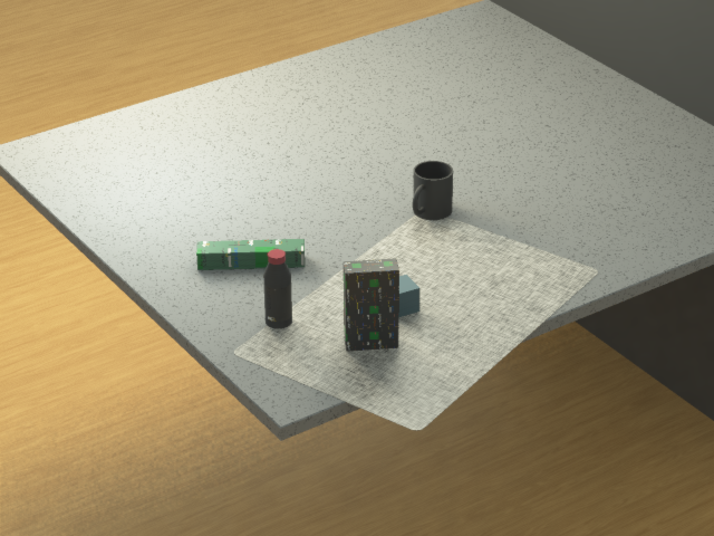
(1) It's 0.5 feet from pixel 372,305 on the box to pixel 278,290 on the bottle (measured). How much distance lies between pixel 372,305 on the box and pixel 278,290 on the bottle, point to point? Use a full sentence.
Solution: From pixel 372,305 on the box to pixel 278,290 on the bottle it is 0.5 feet.
